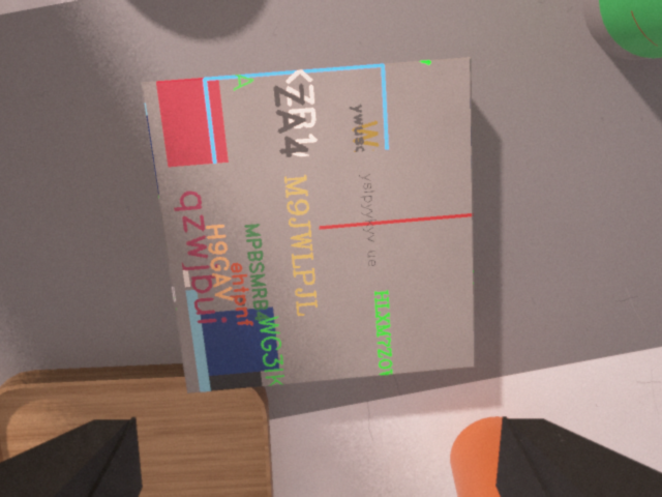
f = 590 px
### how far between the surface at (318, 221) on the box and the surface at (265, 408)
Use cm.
10.8

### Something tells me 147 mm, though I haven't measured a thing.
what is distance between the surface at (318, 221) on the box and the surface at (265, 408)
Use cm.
10.8

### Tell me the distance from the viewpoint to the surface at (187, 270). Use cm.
24.6

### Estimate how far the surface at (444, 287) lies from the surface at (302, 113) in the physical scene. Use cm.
9.5

